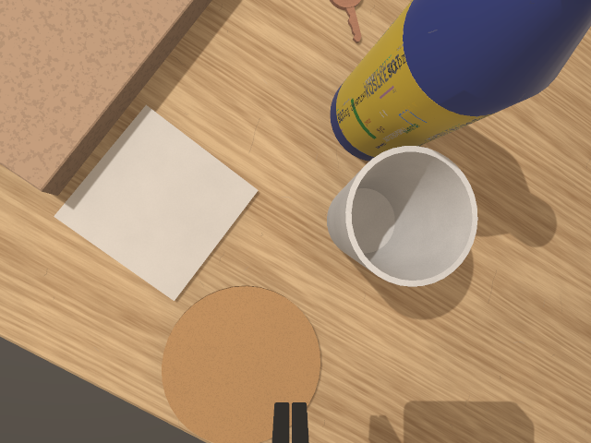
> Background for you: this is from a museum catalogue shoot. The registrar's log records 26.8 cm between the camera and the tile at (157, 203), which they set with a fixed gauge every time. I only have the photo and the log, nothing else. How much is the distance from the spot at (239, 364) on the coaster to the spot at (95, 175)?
14.4 cm
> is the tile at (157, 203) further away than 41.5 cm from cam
no
